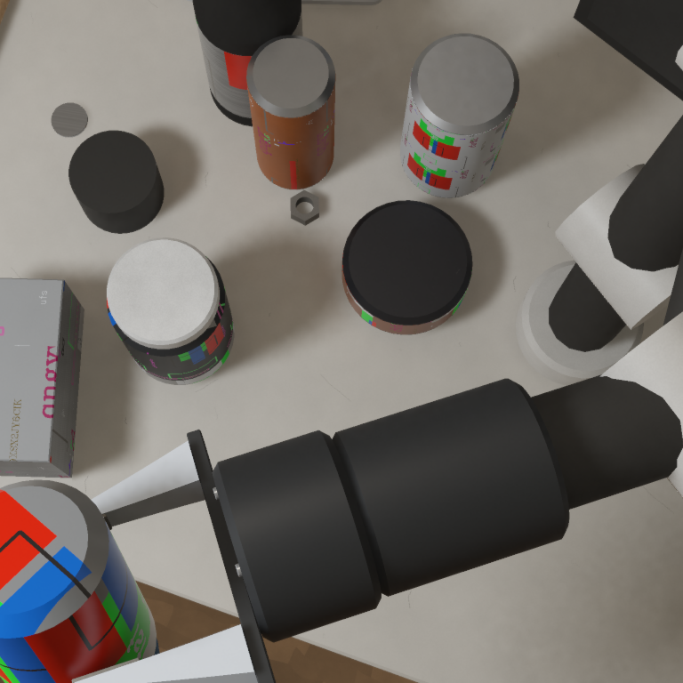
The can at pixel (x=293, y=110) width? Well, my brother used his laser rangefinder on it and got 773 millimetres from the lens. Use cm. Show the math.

Depth ≈ 77.3 cm (given)
Edges: (251, 112), (334, 112)
Size in pixels = 334 - 251 = 83 px
Focal length ≈ 1340 px
Physical size = depth × size in pixels / focal length = 77.3 × 83 / 1340 = 4.8 cm
